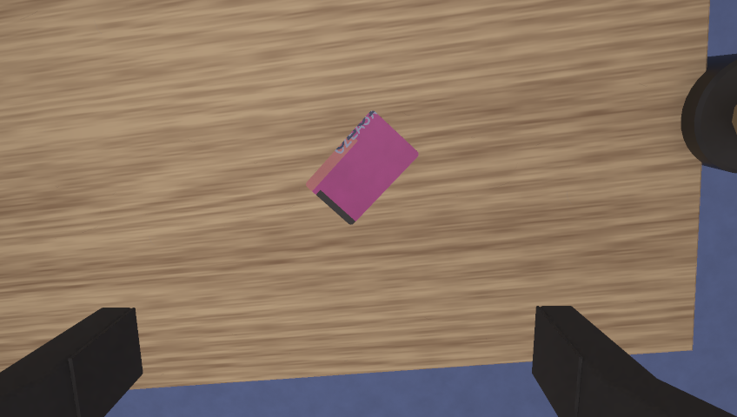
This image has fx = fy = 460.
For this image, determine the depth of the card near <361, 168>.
Estimated at 39 centimeters.

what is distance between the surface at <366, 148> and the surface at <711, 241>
Approximately 119 centimeters.

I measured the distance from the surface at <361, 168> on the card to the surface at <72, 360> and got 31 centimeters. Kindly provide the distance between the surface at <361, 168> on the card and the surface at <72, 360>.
No need to estimate: it's 31 centimeters.

